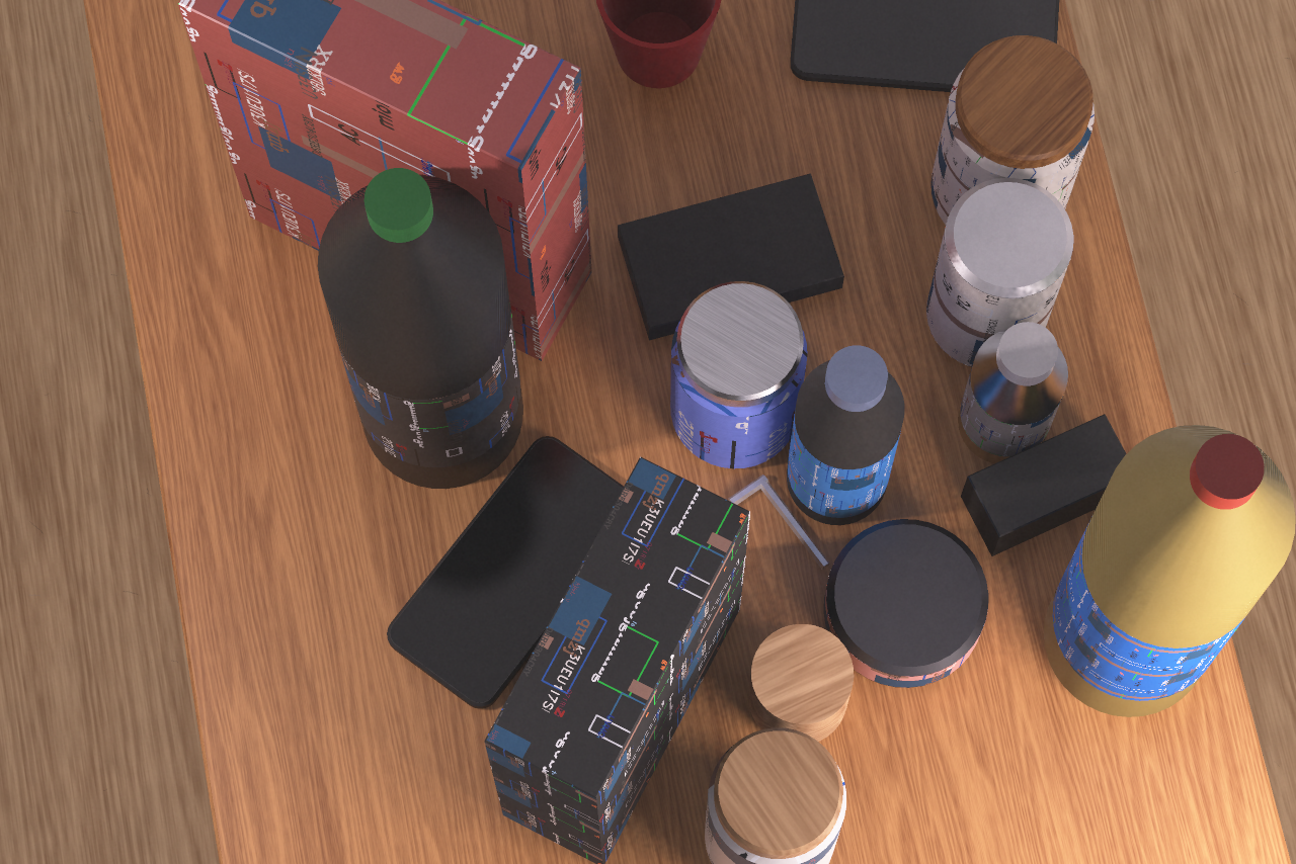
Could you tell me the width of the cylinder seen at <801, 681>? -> Approx. 5 cm
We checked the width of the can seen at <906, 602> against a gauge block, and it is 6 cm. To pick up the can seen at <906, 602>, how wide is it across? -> 6 cm
